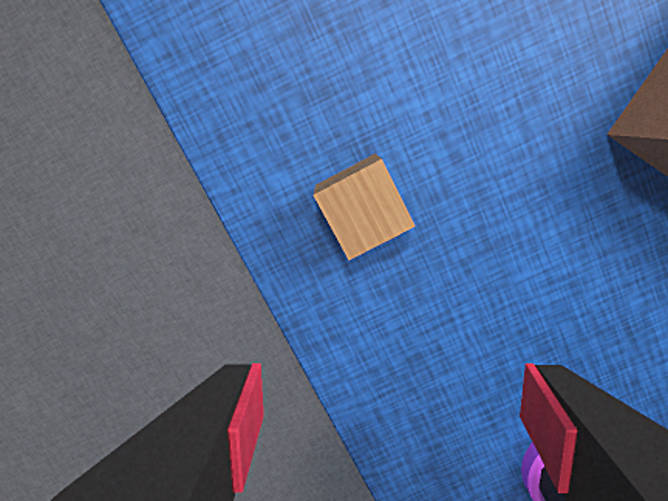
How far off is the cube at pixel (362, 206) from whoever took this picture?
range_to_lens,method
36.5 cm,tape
36.5 cm.
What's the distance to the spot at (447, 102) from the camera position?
39.9 cm.
